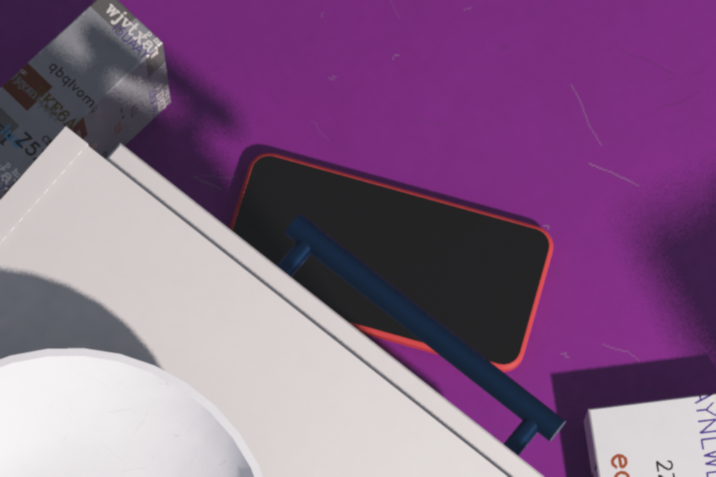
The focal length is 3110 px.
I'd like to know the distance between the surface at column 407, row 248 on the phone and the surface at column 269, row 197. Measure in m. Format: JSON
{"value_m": 0.07}
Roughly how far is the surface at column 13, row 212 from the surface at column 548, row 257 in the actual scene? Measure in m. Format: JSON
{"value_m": 0.35}
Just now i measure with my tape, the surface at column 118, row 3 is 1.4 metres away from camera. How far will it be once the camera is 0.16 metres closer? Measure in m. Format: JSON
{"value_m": 1.24}
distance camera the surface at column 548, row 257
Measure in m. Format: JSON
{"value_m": 1.45}
